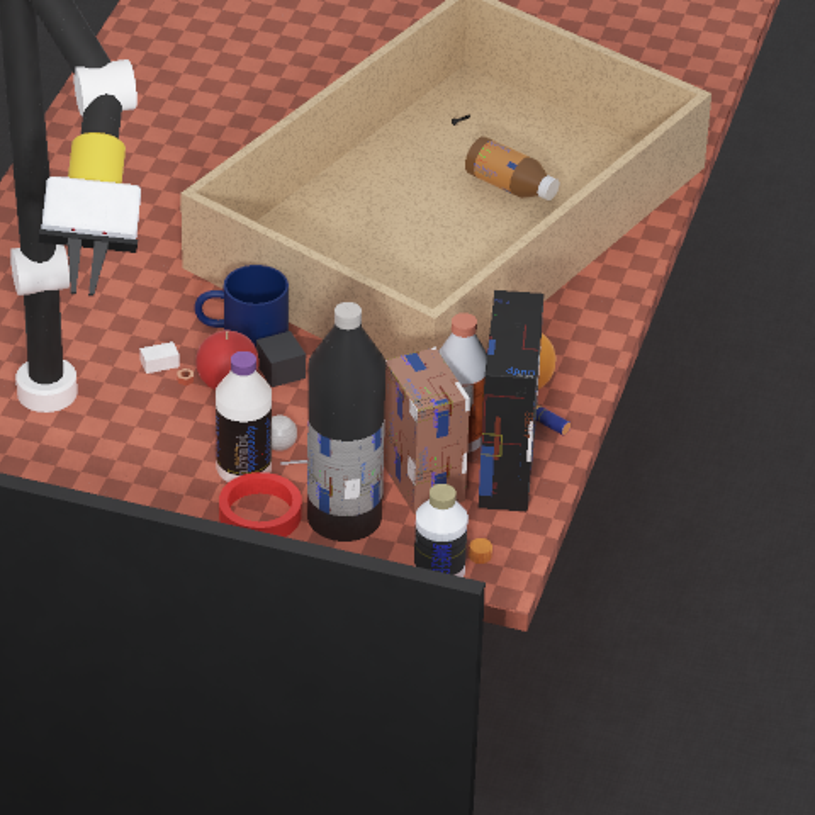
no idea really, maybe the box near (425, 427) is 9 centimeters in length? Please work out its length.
Somewhere around 18 centimeters.
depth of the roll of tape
Roughly 411 centimeters from the viewpoint.
